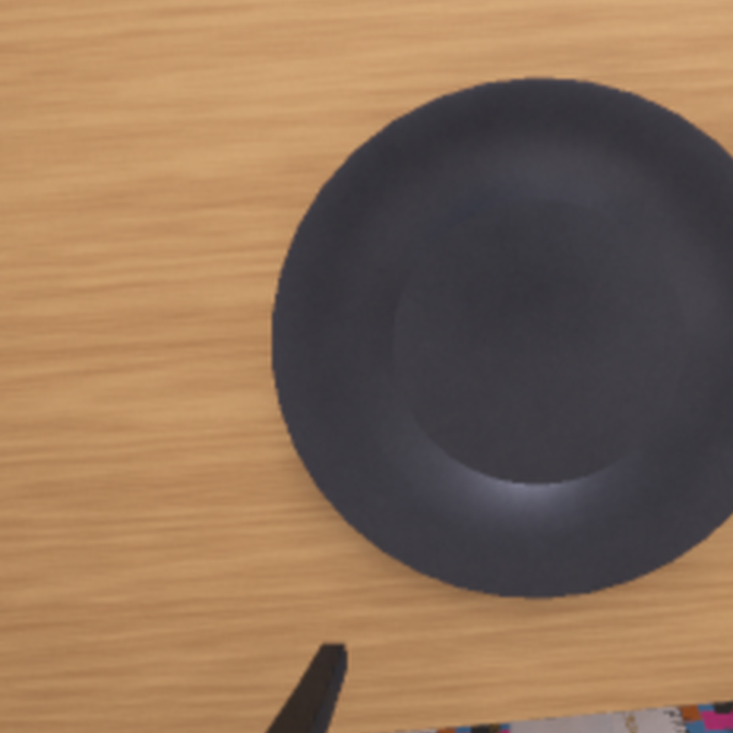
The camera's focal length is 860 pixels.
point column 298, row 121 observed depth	31.4 centimetres
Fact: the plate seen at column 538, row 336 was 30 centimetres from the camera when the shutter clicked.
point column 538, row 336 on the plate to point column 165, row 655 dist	19 centimetres
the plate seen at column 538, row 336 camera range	30 centimetres
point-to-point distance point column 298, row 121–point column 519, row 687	22.9 centimetres
